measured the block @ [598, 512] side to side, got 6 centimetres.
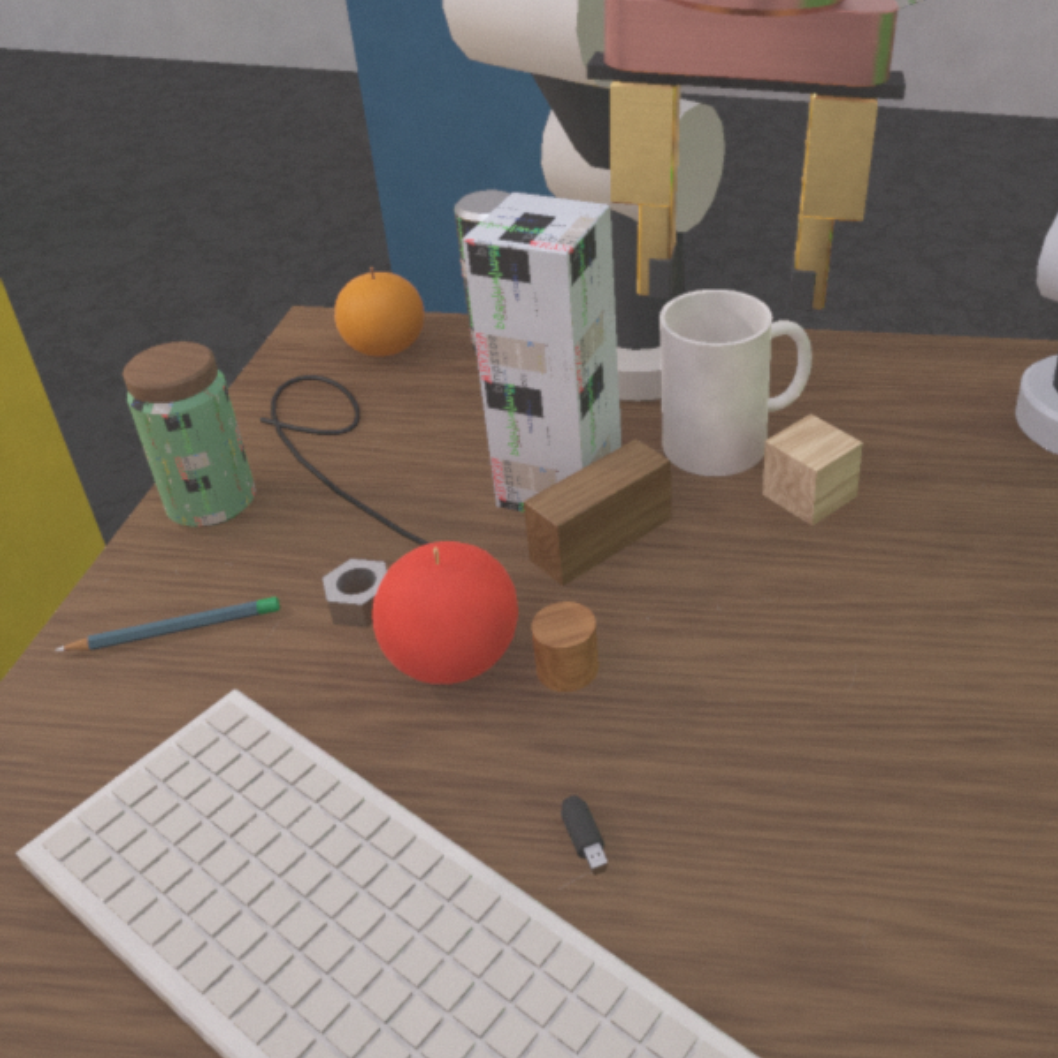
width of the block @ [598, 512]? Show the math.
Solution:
Actual size = 6.0 cm, as given
So the width is 6.0 cm.
